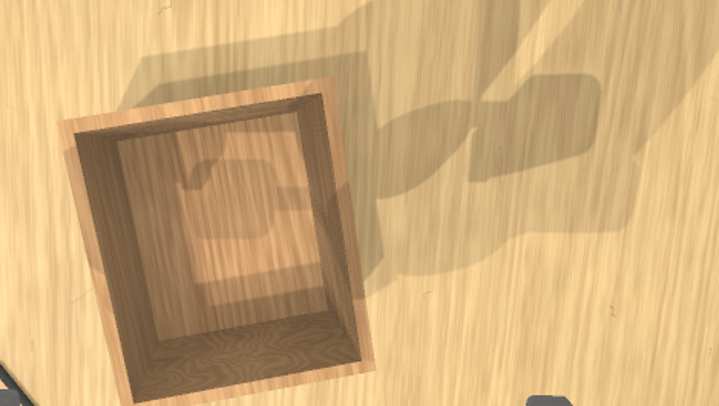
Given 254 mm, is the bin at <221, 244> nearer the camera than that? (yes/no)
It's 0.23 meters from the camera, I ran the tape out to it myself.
Yes
